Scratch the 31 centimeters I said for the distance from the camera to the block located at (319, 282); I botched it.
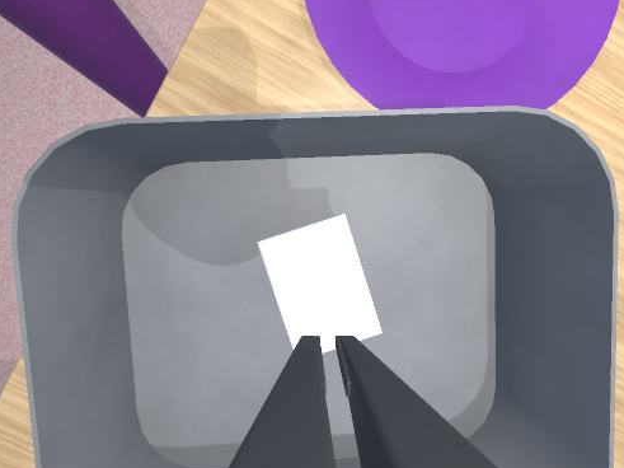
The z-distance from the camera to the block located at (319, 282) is 15 centimeters.
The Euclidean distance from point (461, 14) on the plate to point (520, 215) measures 13 centimeters.
